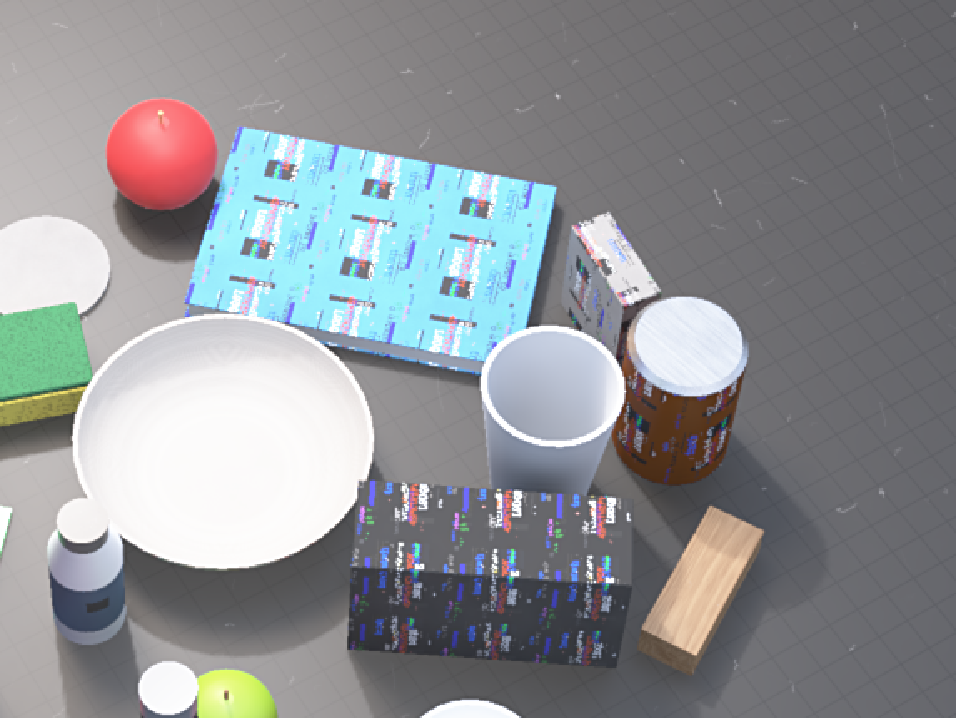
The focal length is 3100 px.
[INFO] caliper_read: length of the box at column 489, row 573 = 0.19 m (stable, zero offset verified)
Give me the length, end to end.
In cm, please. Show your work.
Physical size ≈ 19.0 cm (as stated)
There's nothing to calculate: the length is 19.0 cm.
